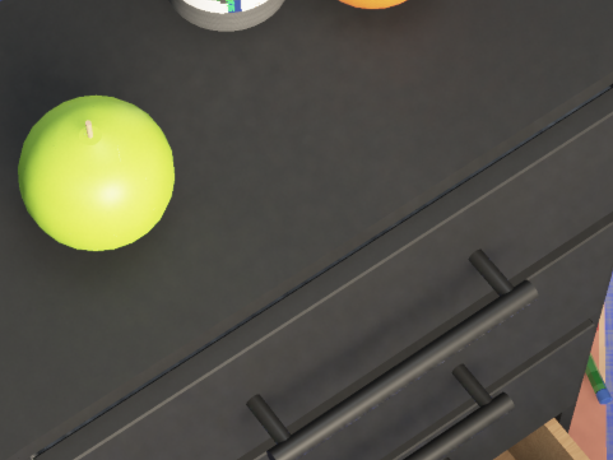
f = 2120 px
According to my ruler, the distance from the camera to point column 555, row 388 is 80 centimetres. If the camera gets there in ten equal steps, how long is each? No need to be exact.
That would be 8 centimetres.
